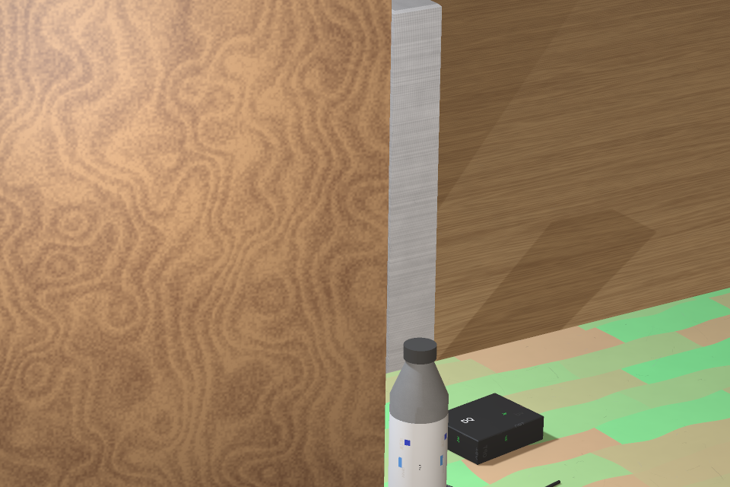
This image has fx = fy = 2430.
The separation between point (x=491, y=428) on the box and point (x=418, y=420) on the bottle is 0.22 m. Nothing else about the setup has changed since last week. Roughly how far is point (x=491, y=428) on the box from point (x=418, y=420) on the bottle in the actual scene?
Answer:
In the real scene, point (x=491, y=428) on the box and point (x=418, y=420) on the bottle are separated by 0.22 m, point to point.
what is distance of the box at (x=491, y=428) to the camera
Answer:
Seen from the camera, the box at (x=491, y=428) lies at a depth of 2.94 m.
